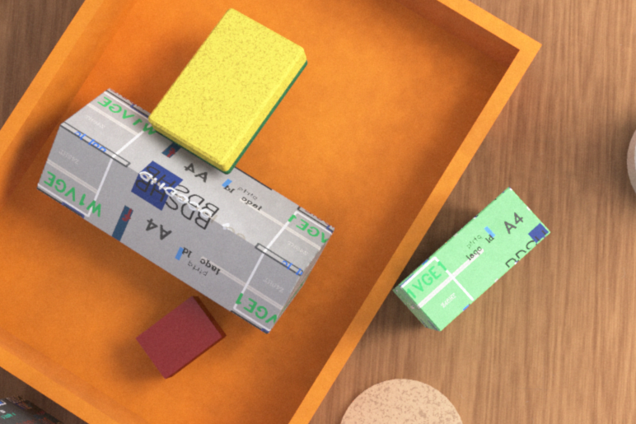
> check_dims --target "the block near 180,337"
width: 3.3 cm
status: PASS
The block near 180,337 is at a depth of 79 cm.
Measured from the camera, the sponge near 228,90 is 77.1 cm away.
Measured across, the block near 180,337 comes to 3.3 cm.
